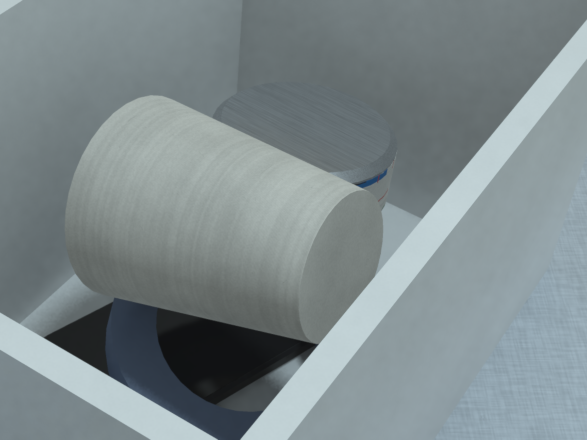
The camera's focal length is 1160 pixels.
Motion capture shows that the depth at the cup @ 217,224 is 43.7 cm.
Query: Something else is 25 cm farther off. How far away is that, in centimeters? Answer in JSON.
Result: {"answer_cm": 68.7}
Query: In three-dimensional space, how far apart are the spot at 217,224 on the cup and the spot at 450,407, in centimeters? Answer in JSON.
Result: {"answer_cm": 17.6}
